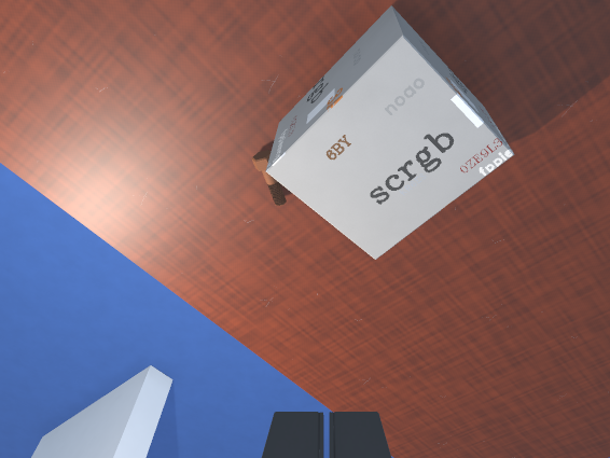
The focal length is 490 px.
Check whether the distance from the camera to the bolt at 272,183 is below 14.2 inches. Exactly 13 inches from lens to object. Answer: yes
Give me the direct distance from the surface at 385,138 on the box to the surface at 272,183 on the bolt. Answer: 4.2 inches
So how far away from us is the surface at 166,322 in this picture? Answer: 48.9 inches
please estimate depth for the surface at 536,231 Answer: 13.8 inches
